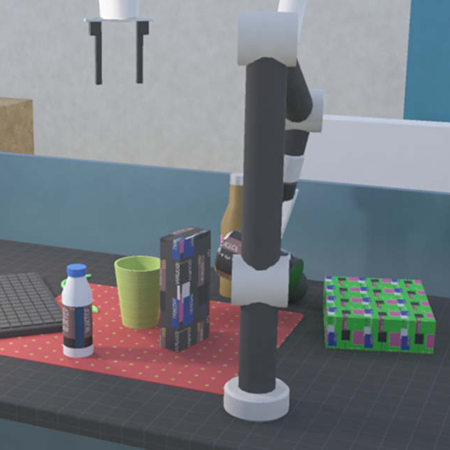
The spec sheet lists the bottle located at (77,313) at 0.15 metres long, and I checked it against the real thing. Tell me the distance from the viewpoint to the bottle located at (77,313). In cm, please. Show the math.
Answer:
Actual size ≈ 15.0 cm (your figure)
Edges: (76, 264), (78, 357)
Size in pixels = √((78 − 76)² + (357 − 264)²) = 93 px
Focal length ≈ 1000 px
Distance = focal length × actual size / size in pixels = 1000 × 15.0 / 93 = 161.3 cm
